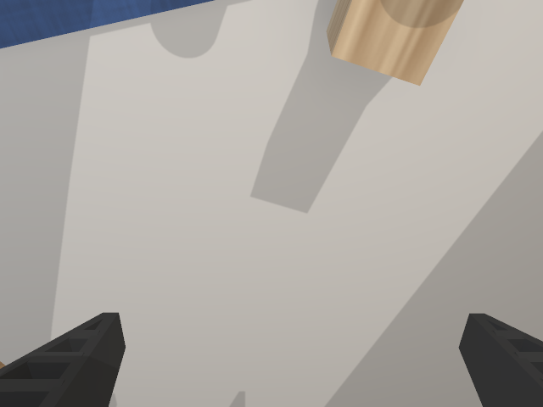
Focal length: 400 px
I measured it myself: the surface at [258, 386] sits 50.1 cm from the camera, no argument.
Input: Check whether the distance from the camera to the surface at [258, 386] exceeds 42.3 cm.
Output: yes
